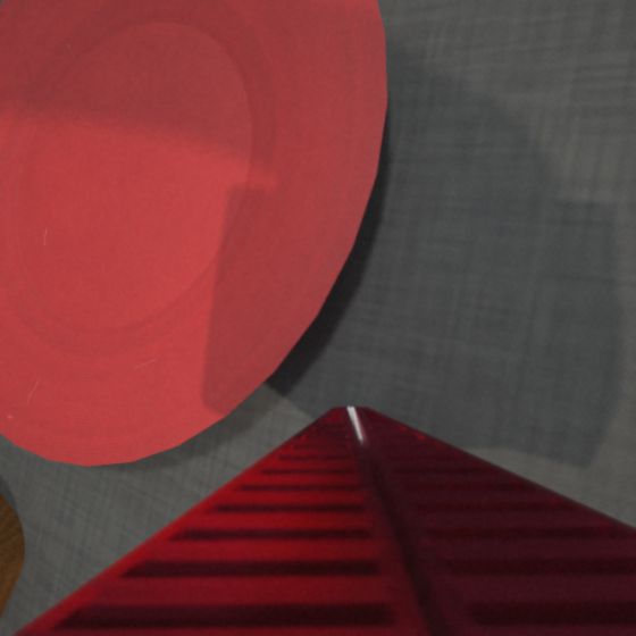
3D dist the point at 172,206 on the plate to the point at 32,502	148 millimeters.
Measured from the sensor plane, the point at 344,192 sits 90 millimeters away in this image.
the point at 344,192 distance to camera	90 millimeters.
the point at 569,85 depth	87 millimeters.
